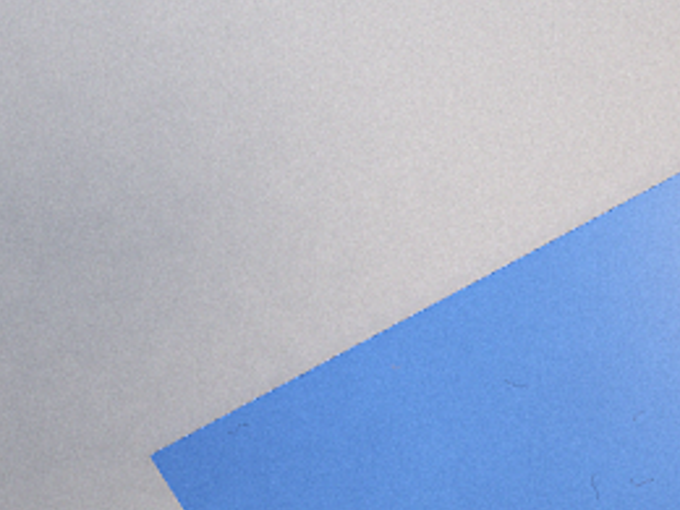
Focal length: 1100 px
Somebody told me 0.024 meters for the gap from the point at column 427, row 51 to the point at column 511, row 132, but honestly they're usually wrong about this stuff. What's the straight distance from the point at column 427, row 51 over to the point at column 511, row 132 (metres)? 0.031 meters.
